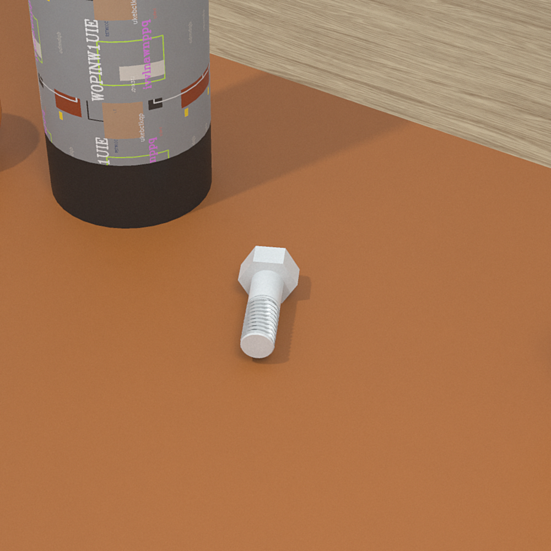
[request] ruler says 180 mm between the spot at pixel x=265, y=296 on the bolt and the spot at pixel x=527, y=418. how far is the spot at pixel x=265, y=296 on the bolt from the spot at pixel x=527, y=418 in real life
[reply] I get 180 mm.
